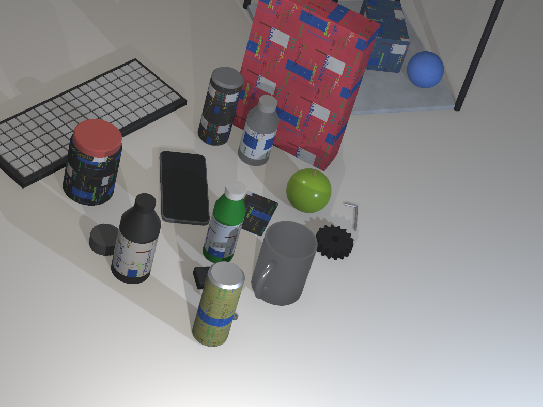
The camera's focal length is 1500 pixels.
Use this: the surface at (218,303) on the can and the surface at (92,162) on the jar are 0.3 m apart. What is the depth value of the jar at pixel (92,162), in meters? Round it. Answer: 2.1
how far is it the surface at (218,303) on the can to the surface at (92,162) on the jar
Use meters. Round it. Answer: 0.3
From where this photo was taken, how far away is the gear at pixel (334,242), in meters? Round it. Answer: 2.2
